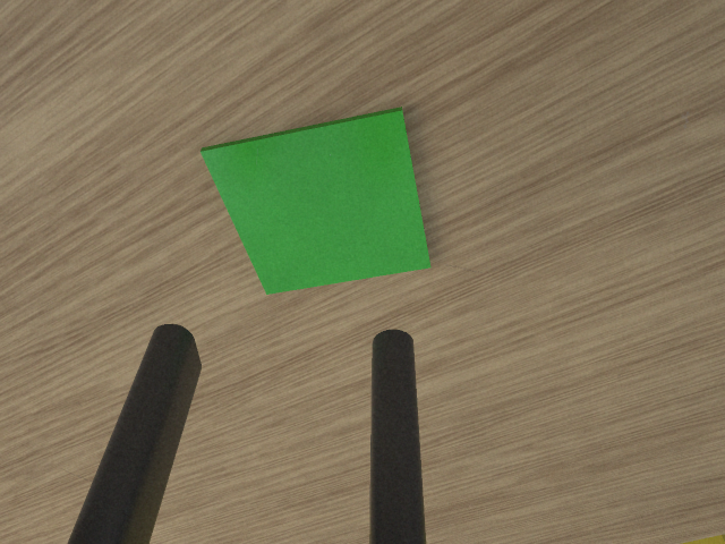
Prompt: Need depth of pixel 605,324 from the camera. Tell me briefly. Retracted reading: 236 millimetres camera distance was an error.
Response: Approximately 192 millimetres.

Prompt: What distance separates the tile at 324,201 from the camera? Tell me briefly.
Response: I'd say 155 millimetres.

